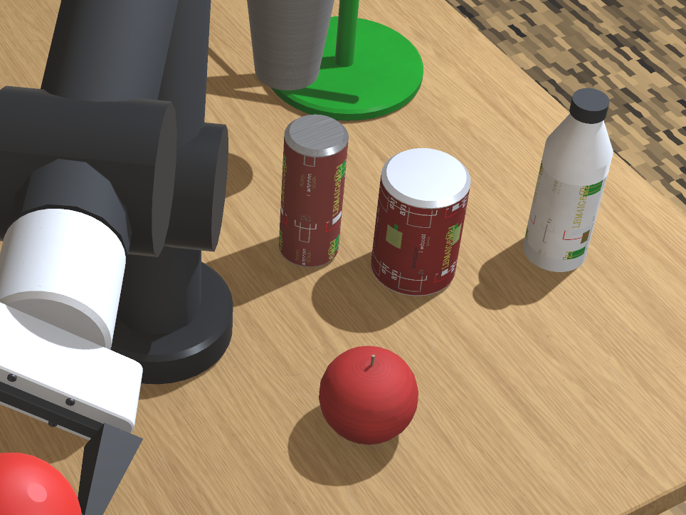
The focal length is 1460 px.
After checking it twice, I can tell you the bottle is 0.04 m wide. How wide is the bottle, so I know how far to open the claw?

0.04 m

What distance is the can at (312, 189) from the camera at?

0.87 m

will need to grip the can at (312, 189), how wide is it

0.04 m

